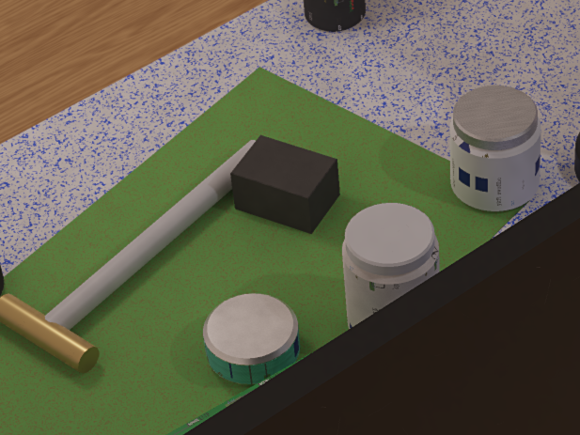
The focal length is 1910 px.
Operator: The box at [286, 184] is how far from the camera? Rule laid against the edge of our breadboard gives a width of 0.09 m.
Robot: roughly 1.8 m
